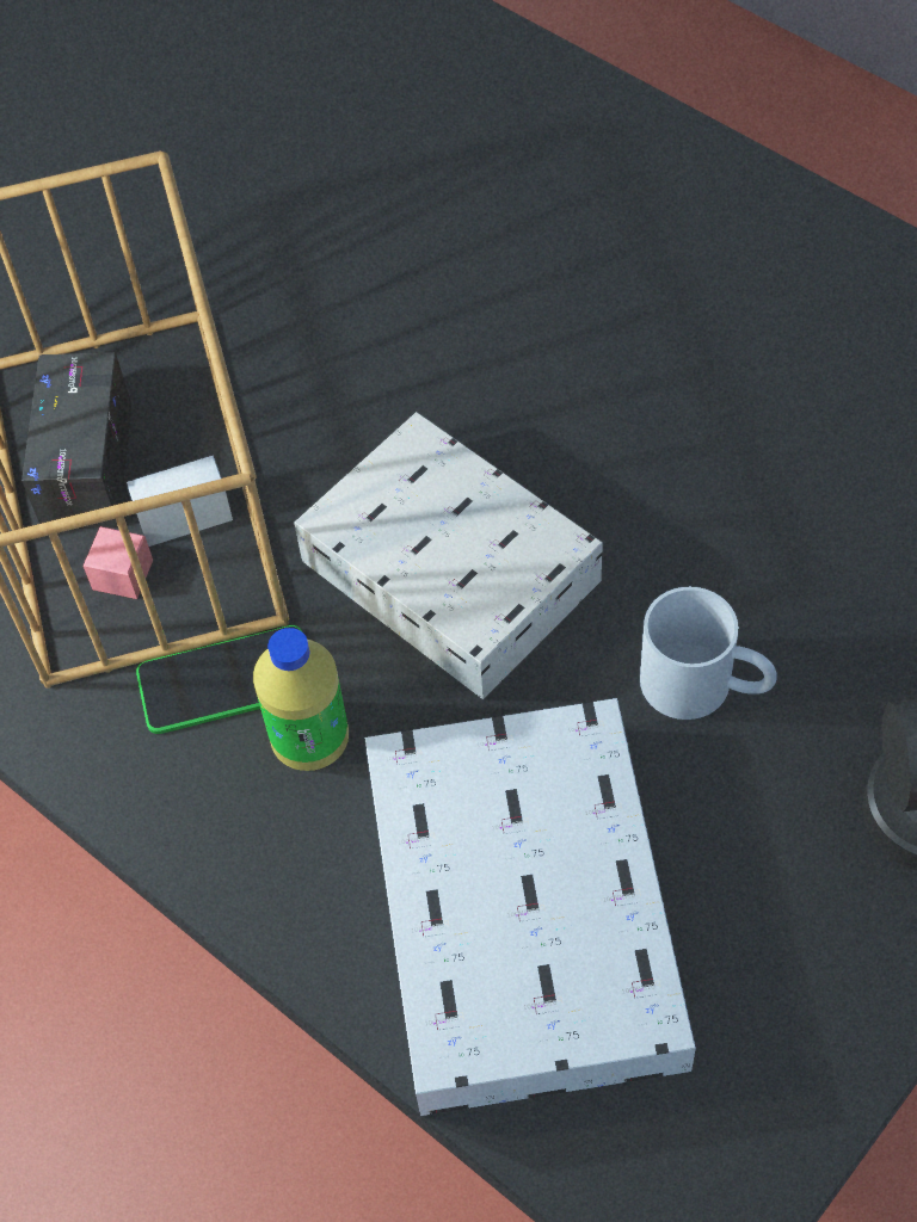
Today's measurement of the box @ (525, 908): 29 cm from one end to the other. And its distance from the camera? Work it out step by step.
True size ~ 29.0 cm (given)
Edge pixels: (498, 718), (559, 1092)
Size in the image = sqrt((559 - 498)**2 + (1092 - 718)**2) = 379 px
Focal length ~ 1910 px
Depth = focal length * true size / size in the image = 1910 * 29.0 / 379 = 146.1 cm
